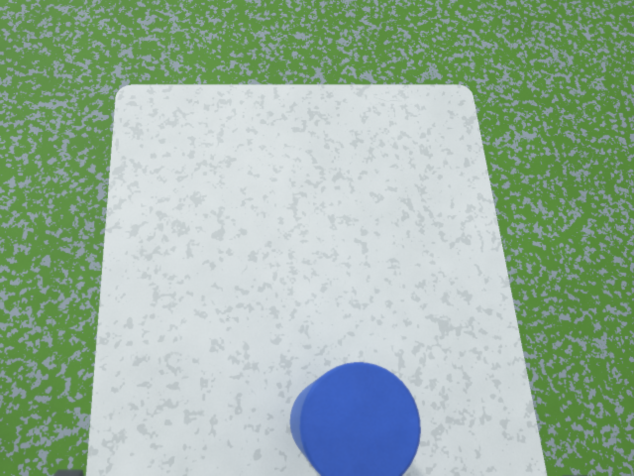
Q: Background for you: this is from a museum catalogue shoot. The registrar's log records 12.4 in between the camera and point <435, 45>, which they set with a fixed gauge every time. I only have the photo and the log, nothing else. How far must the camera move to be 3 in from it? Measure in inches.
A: 9.4 in
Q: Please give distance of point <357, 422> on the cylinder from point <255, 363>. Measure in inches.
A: approx. 3.8 in
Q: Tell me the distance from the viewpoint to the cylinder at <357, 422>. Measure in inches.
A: approx. 6 in
